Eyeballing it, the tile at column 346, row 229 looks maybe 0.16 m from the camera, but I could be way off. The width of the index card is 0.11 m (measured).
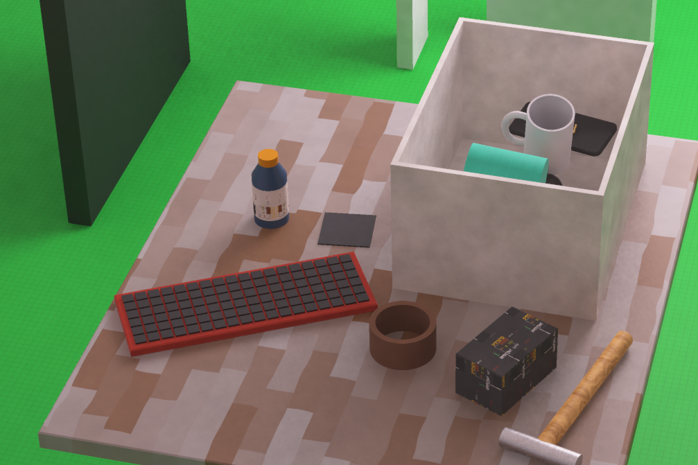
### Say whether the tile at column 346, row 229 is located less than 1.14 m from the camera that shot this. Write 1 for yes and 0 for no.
0

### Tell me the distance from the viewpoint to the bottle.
3.24 m

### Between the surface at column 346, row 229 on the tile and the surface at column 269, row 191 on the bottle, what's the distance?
0.13 m

